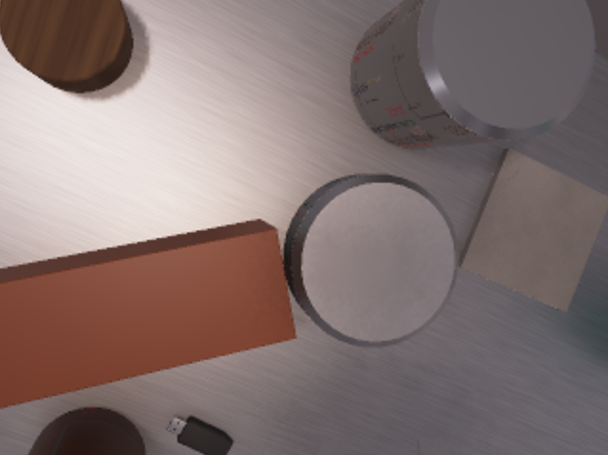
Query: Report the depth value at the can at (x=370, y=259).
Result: around 12.4 inches
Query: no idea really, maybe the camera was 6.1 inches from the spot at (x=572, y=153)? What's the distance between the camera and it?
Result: around 14.5 inches
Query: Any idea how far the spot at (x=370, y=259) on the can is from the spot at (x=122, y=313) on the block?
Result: around 4.5 inches
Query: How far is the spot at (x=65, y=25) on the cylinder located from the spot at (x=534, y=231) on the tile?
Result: around 10.1 inches
